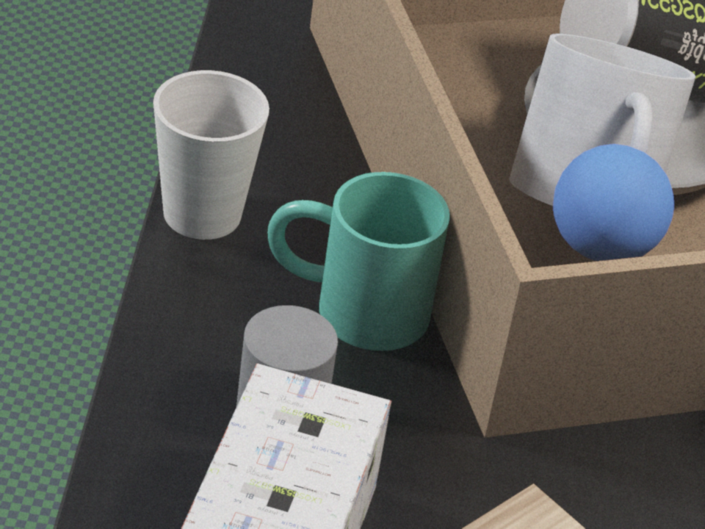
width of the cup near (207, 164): 6.1 cm
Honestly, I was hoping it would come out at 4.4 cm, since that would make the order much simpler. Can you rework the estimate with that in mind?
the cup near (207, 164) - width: 6.1 cm
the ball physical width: 6.6 cm
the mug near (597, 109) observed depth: 115.4 cm
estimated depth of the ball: 107 cm
